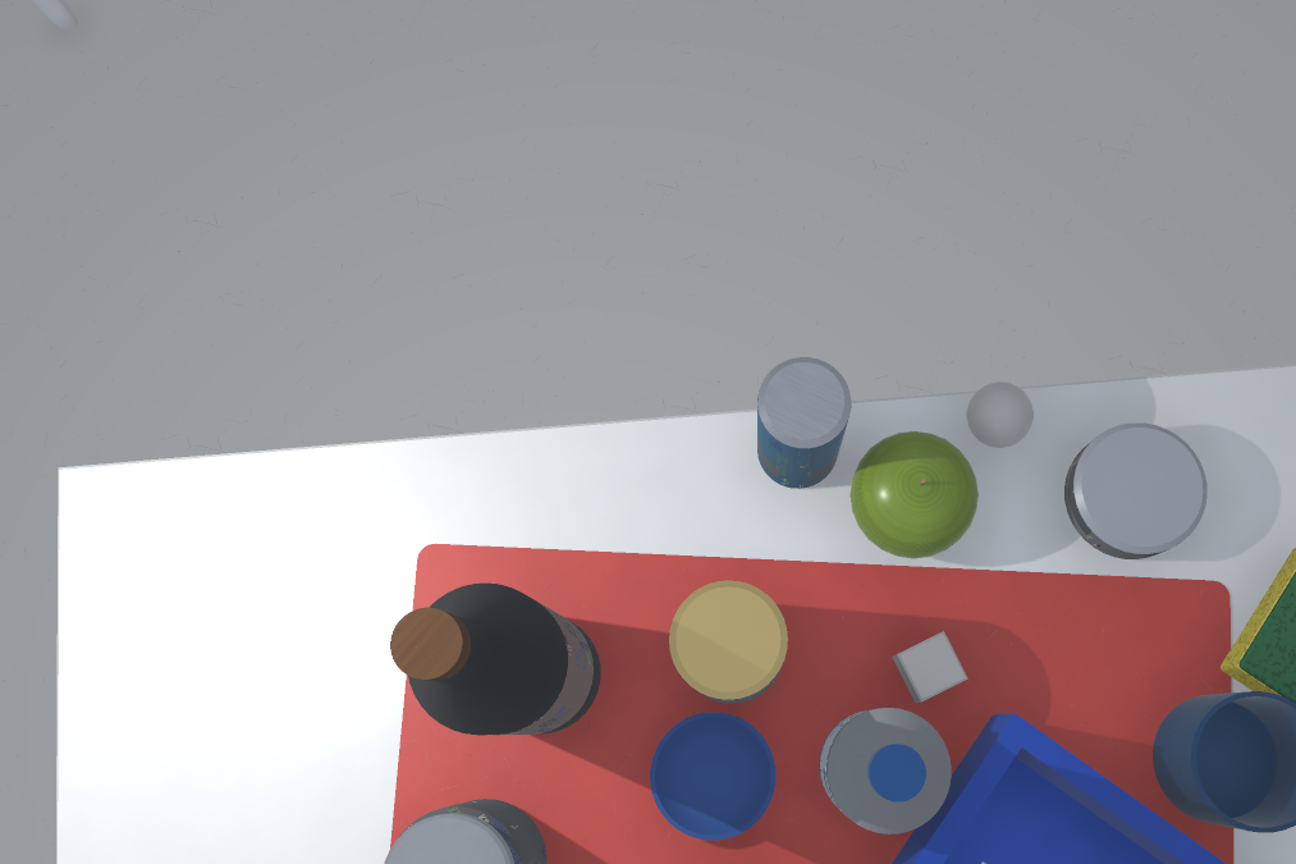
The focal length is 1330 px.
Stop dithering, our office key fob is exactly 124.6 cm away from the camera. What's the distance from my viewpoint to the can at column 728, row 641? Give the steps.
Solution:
Real size ≈ 6.5 cm
Edges: (676, 614), (781, 667)
Size in the image = √((781 - 676)² + (667 - 614)²) = 118 px
Depth = focal length · real size / size in the image = 1330 · 6.5 / 118 = 73.3 cm
